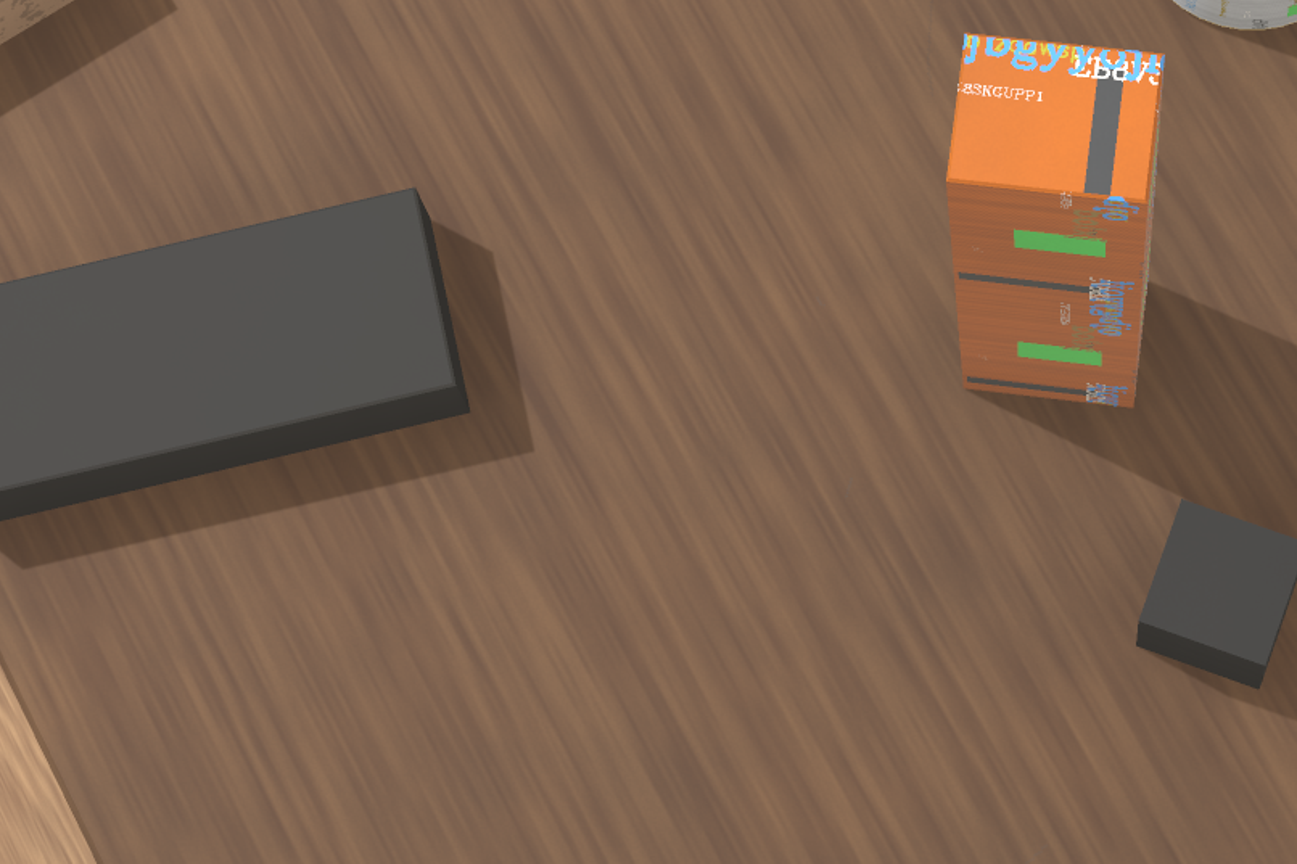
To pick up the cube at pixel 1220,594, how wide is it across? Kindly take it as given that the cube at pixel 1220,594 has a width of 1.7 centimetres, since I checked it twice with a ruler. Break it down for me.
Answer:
Actual size ~ 1.7 cm, as given
There's nothing to calculate: the width is 1.7 cm.
